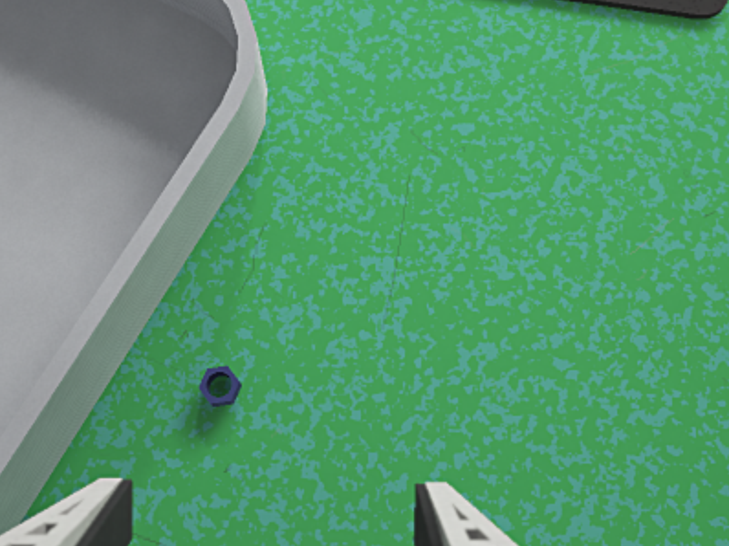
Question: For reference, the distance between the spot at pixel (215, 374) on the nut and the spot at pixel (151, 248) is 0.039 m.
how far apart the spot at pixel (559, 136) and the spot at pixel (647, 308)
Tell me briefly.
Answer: Straight line: 0.058 m.

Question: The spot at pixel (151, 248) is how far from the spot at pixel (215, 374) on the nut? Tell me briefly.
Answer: I'll go with the given 0.039 m.

